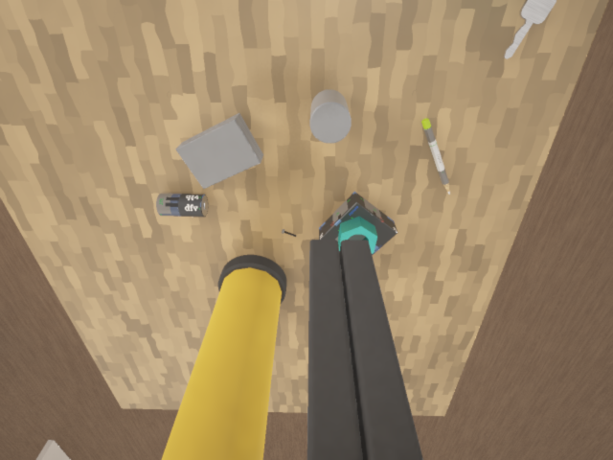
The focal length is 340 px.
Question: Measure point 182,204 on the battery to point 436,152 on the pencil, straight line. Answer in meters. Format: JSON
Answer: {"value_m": 0.275}

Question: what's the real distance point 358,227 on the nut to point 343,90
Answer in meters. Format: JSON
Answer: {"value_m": 0.135}

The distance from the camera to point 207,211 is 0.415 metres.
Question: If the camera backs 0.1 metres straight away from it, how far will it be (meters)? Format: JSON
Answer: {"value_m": 0.515}

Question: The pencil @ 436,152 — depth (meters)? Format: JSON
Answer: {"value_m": 0.367}

